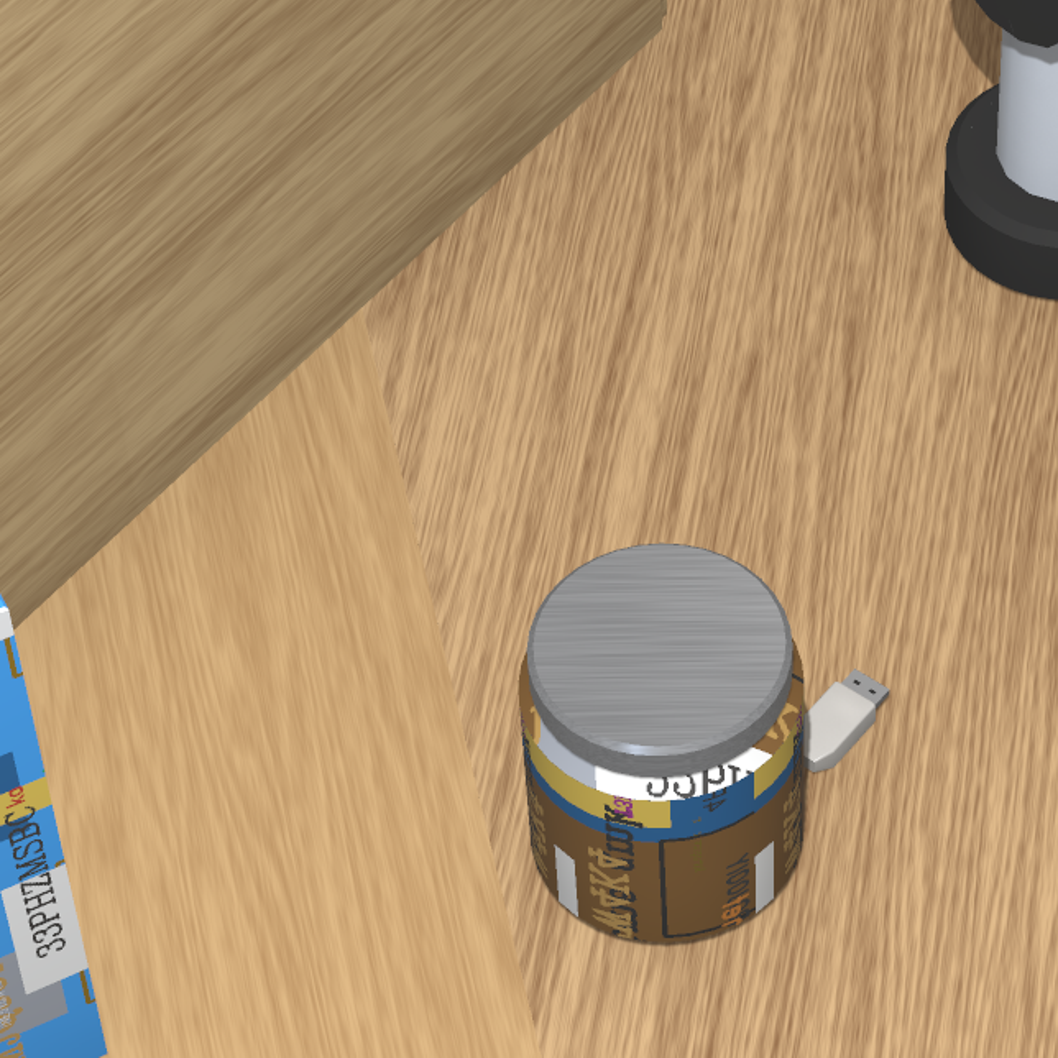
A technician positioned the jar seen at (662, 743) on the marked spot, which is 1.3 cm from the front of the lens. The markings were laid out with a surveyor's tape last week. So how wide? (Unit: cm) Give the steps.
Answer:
1.3 cm can't be right, so I'll go by the picture.
Depth ≈ 133.5 cm
Edges: (523, 743), (804, 743)
Apparent size = 804 − 523 = 281 px
Focal length ≈ 4430 px
Actual size = depth × apparent size ÷ focal length = 133.5 × 281 ÷ 4430 = 8.5 cm
